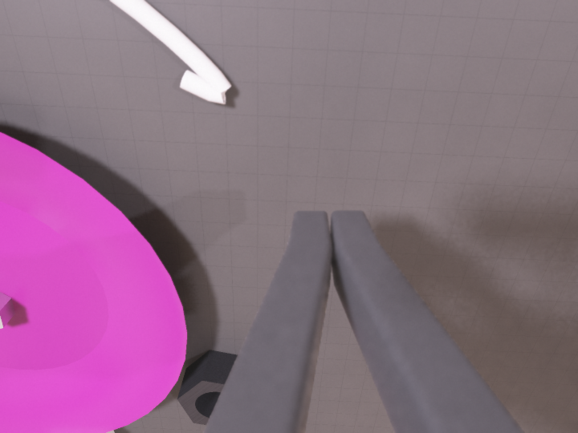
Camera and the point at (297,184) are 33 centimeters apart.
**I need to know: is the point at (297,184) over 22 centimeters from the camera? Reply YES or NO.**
YES

